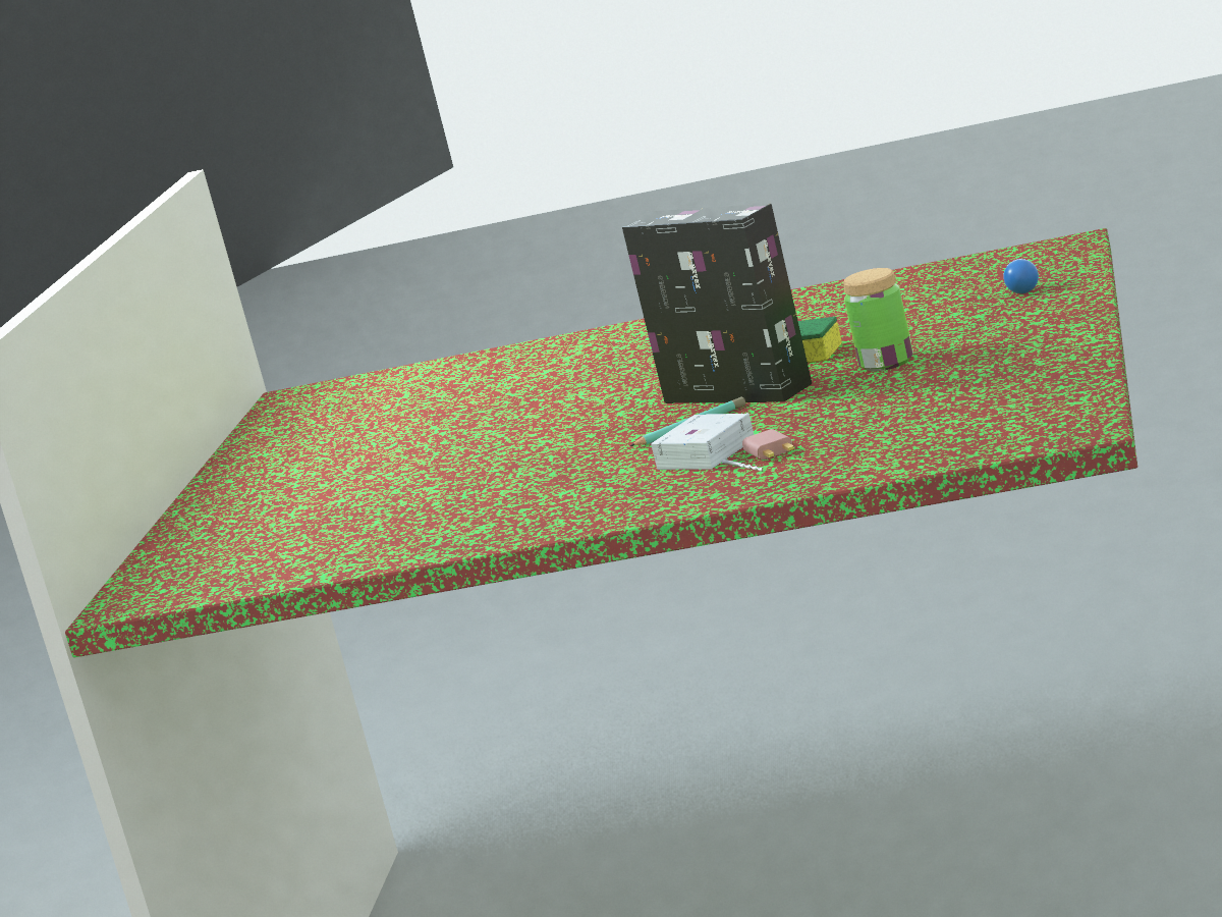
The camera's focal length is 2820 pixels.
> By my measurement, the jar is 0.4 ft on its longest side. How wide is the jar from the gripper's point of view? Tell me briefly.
The physical width of the jar comes out to 0.2 ft.
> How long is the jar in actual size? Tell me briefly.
The overall length of the jar works out to 0.4 ft.
